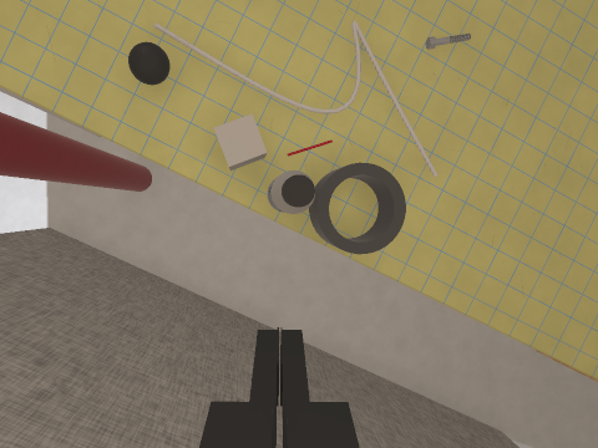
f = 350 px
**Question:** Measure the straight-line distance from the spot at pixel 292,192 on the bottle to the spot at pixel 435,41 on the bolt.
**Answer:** My estimate is 11.2 inches.

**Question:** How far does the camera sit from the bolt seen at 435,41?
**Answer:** The camera is 17.2 inches from the bolt seen at 435,41.

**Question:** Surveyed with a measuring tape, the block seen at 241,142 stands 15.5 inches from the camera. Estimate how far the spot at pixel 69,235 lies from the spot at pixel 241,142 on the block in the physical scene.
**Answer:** Straight line: 43 inches.

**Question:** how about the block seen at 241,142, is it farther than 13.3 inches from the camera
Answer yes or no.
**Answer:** Yes

